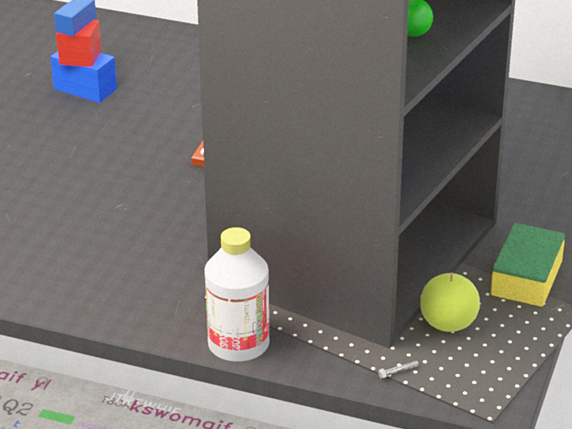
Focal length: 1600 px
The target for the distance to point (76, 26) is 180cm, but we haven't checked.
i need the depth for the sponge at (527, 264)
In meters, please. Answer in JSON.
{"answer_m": 1.78}

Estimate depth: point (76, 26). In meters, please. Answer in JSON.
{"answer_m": 2.1}

